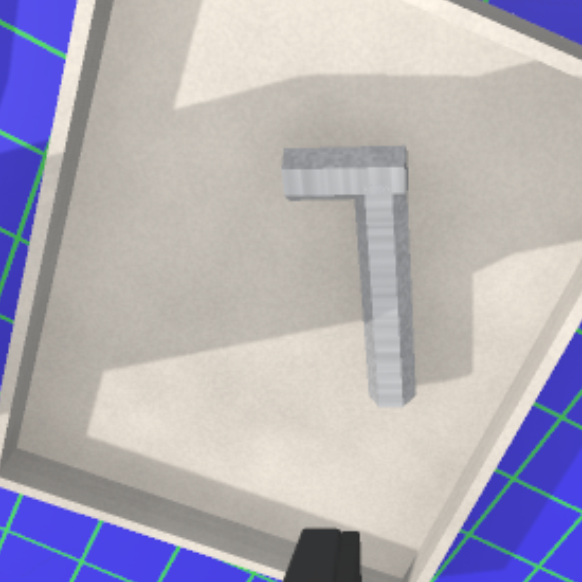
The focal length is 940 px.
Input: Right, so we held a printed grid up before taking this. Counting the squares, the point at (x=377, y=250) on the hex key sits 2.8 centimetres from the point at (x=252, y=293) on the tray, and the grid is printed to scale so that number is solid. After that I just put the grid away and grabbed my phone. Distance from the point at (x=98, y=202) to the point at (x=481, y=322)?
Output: 7.1 centimetres
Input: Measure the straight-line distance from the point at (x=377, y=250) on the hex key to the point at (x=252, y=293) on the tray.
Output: I get 2.8 centimetres.
